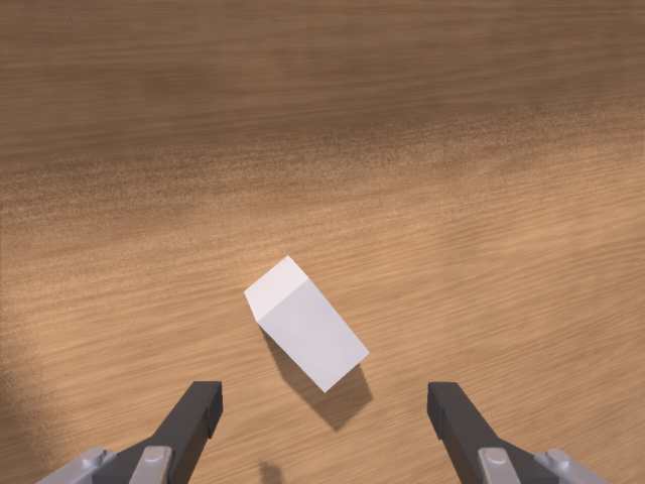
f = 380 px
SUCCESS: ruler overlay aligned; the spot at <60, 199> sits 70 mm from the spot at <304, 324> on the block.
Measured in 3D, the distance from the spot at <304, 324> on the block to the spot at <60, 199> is 70 mm.
